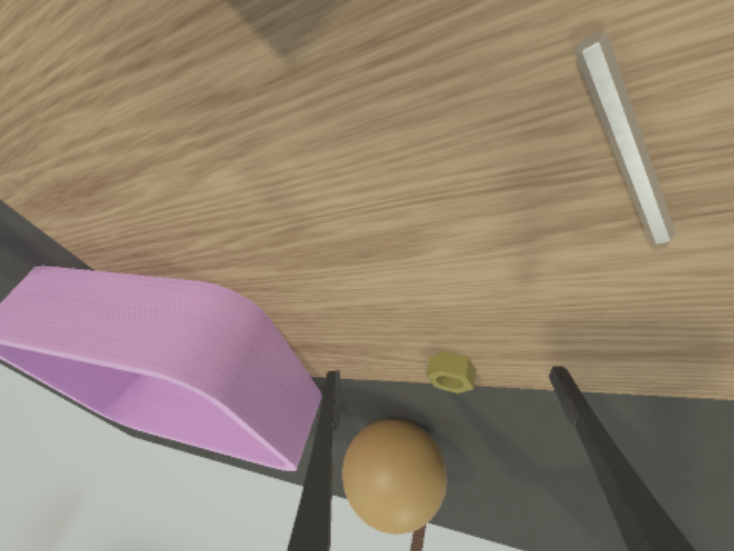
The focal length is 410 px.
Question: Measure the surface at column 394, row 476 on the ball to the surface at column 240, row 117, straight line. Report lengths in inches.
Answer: 8.2 inches

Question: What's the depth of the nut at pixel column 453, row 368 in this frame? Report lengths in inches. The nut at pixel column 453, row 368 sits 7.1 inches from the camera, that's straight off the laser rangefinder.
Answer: 7.1 inches

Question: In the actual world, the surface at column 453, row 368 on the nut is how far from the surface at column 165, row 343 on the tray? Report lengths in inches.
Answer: 4.9 inches

